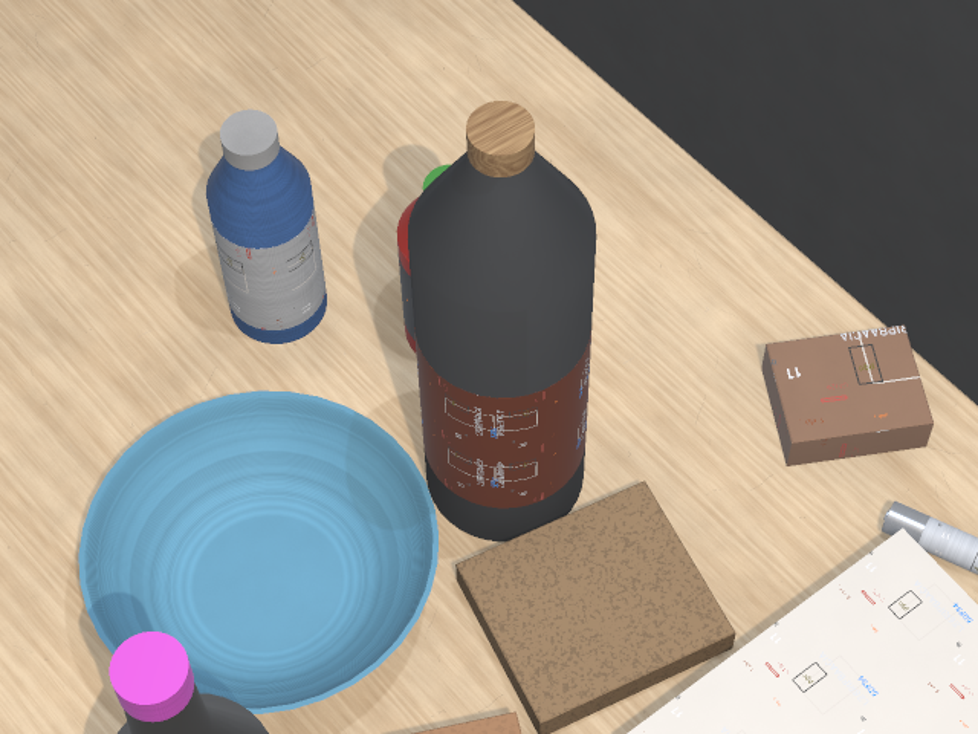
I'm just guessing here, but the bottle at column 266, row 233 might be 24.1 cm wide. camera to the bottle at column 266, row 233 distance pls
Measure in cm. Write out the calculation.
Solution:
Physical span ~ 5.5 cm
Endpoints: (215, 234), (314, 219)
Span in pixels = sqrt((314 - 215)**2 + (234 - 219)**2) = 100 px
Focal length ~ 2140 px
Distance = focal length * physical span / span in pixels = 2140 * 5.5 / 100 = 117.7 cm
